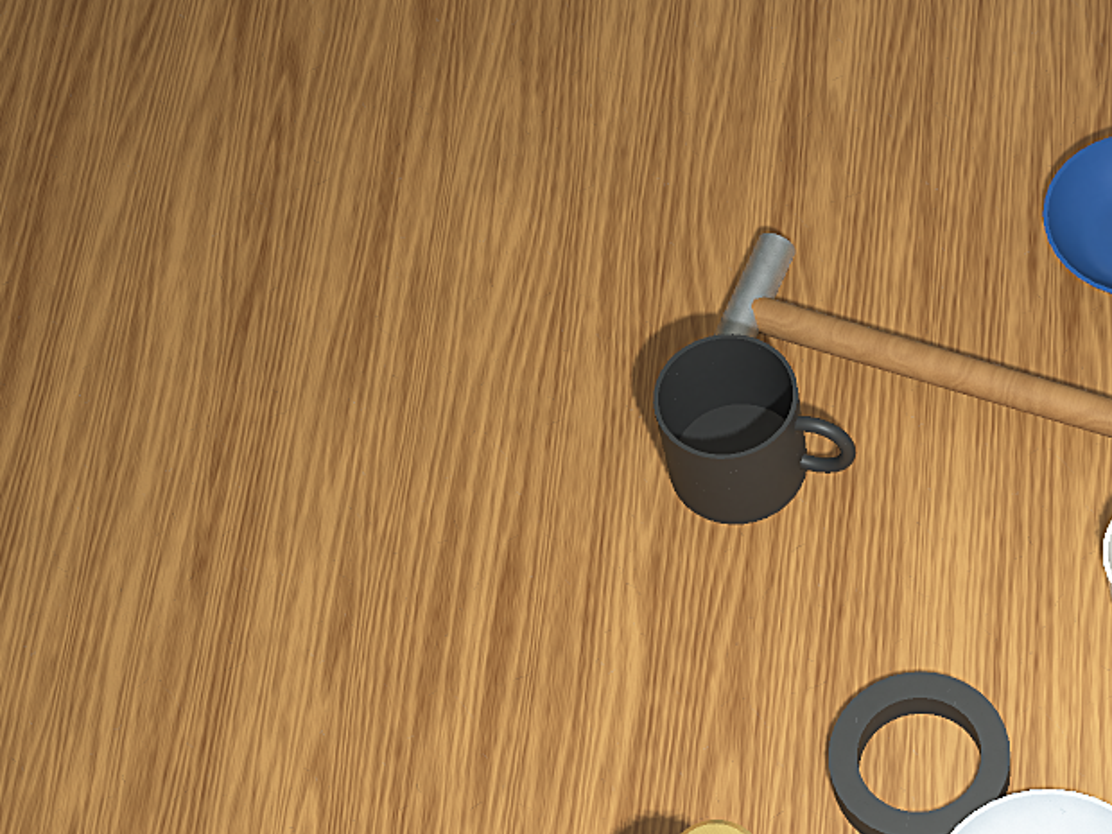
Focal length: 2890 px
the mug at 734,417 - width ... 0.1 meters
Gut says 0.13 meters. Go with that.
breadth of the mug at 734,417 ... 0.1 meters
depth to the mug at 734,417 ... 1.9 meters
